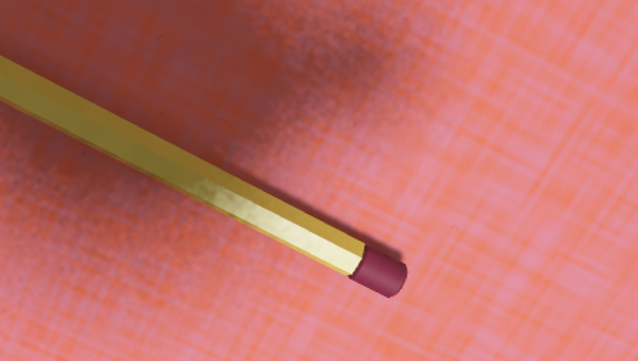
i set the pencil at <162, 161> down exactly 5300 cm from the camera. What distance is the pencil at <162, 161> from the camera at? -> I think there's been a mix-up: it looks like 22.2 cm, not 5300 cm.
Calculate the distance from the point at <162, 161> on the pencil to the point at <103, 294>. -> The distance is about 4.7 cm.
